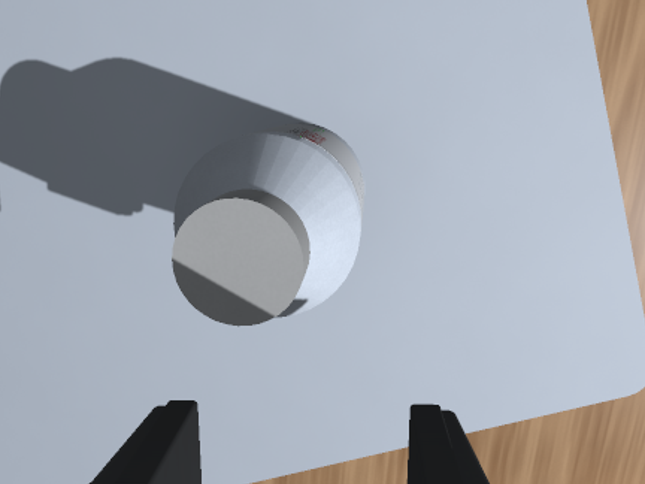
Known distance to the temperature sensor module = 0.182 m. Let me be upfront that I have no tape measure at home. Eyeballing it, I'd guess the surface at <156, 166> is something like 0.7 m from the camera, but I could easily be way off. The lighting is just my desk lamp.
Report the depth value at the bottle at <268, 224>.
Depth: 0.124 m.

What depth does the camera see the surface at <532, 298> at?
Roughly 0.239 m.

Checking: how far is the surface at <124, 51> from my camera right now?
0.23 m from the camera.

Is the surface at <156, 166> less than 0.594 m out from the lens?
yes

